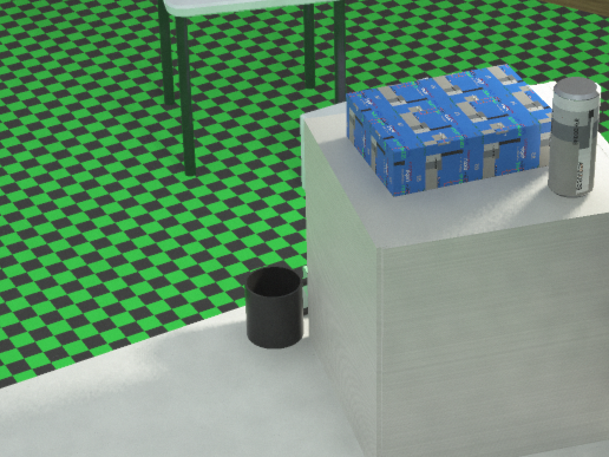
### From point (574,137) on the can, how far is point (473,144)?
Around 0.12m.

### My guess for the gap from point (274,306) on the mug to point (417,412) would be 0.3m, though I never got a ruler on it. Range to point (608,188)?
About 2.07m.

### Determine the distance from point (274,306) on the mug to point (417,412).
That's roughly 0.32m.

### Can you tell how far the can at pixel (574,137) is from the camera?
Roughly 2.01m from the viewpoint.

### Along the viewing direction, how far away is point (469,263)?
Estimated at 2.02m.

